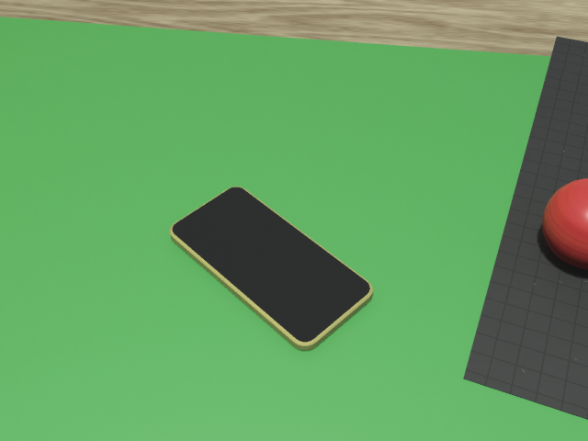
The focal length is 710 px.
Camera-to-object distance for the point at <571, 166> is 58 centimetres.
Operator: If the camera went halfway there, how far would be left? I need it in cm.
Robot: 29 centimetres
